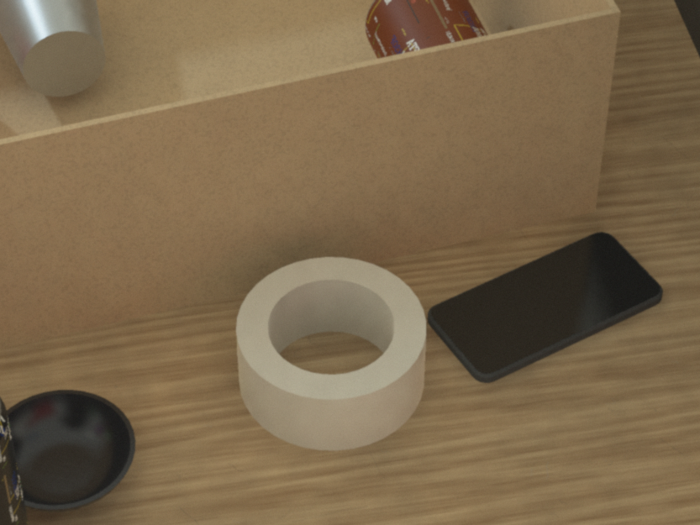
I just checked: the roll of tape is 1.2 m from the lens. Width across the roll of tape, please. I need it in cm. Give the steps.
Distance ≈ 120.0 cm (from the question)
Edge pixels: (238, 353), (424, 353)
Span in pixels = 424 - 238 = 186 px
Focal length ≈ 2050 px
Physical span = distance · span in pixels / focal length = 120.0 · 186 / 2050 = 10.9 cm
